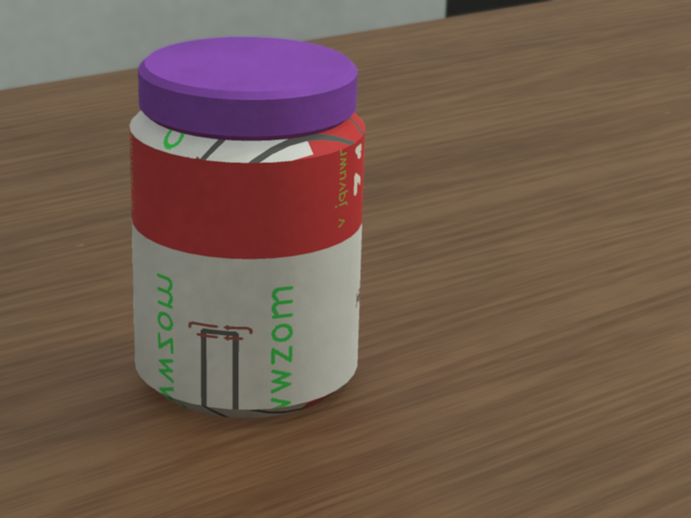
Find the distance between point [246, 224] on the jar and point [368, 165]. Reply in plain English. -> ~0.267 meters
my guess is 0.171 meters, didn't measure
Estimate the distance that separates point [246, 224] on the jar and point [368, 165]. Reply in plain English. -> They're about 0.267 meters apart.
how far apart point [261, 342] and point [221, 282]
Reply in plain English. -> It comes to 0.023 meters.
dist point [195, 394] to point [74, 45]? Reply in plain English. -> Roughly 3.332 meters.
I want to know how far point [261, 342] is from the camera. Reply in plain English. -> I'd estimate 0.506 meters.
